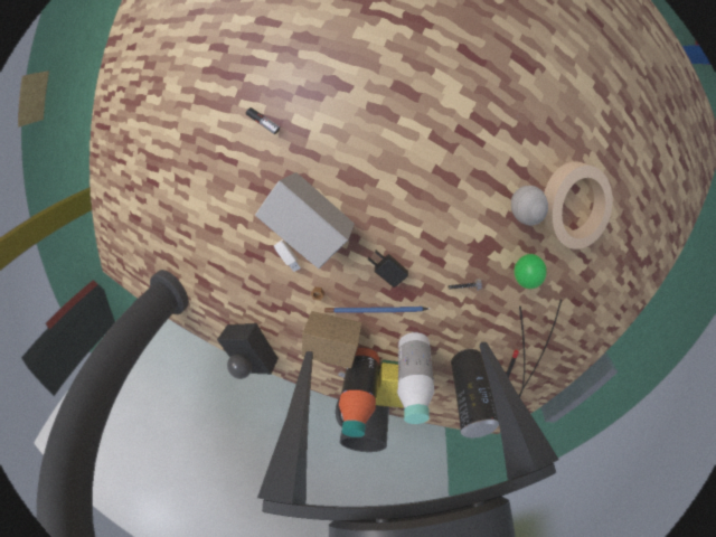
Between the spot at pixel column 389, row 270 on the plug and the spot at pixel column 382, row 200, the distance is 79mm.
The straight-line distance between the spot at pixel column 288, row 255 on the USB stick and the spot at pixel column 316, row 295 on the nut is 69mm.
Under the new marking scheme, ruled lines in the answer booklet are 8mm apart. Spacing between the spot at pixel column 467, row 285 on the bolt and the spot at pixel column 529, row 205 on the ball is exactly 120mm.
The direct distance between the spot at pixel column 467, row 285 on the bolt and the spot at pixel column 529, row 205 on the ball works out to 120mm.
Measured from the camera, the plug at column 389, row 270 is 273mm away.
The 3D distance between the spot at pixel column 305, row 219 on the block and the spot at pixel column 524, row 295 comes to 284mm.
